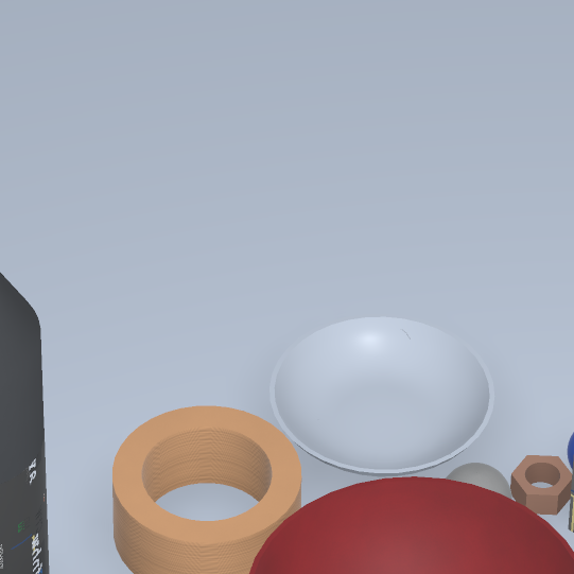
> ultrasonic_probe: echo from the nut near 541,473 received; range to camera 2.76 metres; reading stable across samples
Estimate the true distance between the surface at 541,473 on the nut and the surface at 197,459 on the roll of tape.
0.2 metres
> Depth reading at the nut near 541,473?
Based on your figure, 2.76 metres.
